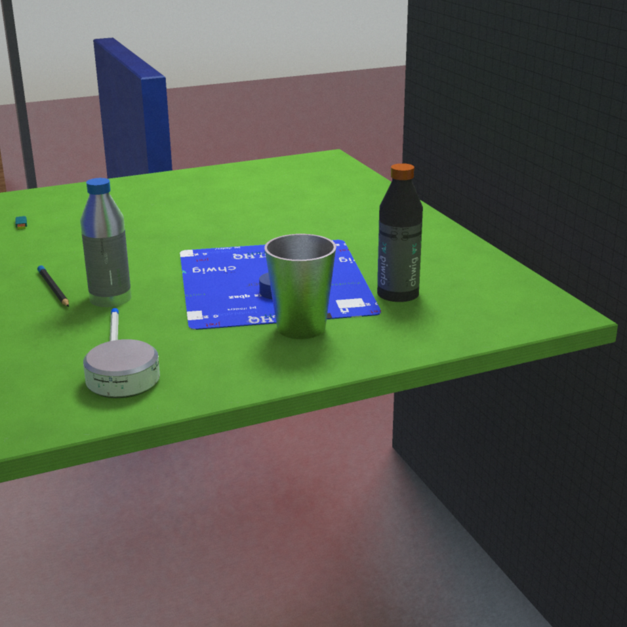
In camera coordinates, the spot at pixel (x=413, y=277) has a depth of 130.8 centimetres.
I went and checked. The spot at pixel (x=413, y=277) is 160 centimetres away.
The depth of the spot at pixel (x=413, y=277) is 160 centimetres.
